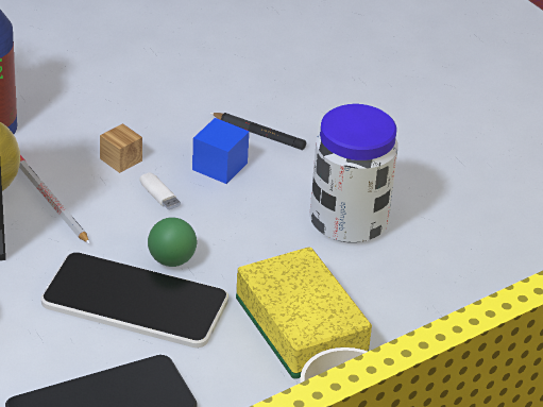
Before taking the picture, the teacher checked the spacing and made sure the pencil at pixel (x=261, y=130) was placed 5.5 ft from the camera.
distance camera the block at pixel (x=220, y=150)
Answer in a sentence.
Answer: The camera is separated from the block at pixel (x=220, y=150) by 5.3 ft.
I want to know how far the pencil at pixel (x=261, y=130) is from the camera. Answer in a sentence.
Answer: In camera coordinates, the pencil at pixel (x=261, y=130) has a depth of 5.5 ft.
